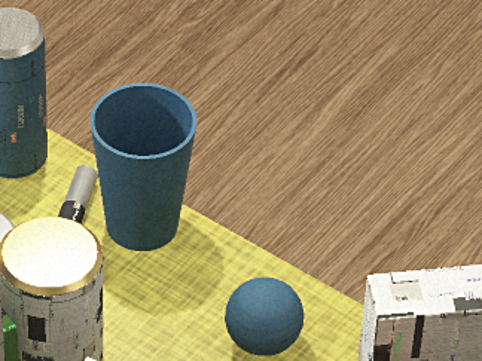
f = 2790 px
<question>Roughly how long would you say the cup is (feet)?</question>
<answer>0.4 ft.</answer>
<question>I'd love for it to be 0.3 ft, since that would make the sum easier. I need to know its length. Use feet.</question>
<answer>0.4 ft.</answer>
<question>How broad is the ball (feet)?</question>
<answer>0.2 ft.</answer>
